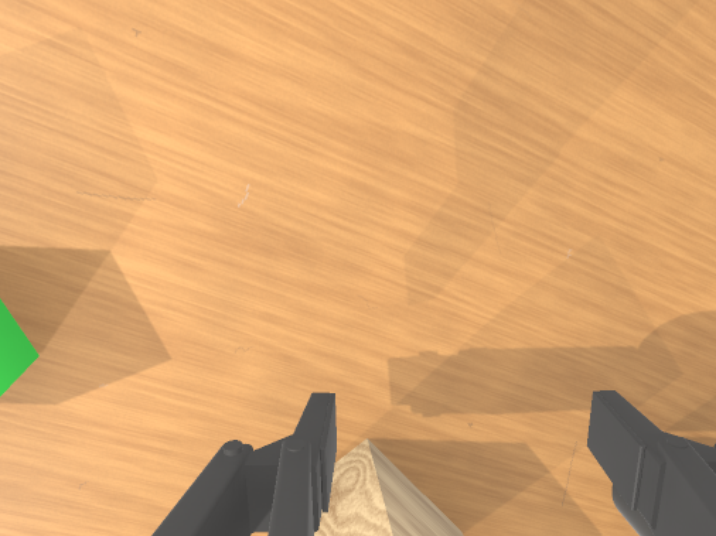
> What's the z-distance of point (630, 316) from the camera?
0.197 m
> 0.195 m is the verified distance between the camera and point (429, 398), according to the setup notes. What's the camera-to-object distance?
0.195 m
